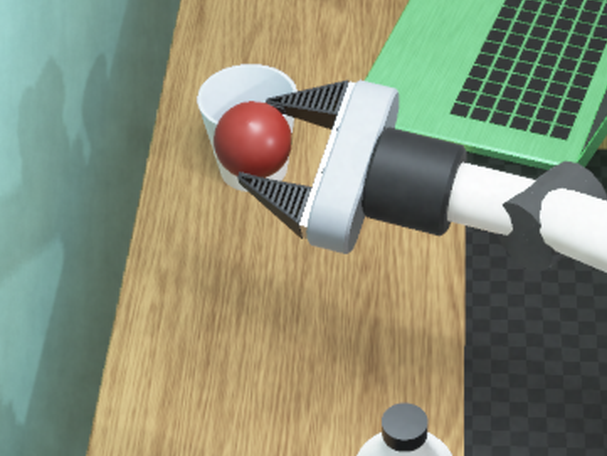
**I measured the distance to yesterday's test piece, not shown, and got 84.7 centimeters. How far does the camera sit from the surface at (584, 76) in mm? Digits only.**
1518

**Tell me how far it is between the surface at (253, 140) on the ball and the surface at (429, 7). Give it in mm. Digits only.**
506

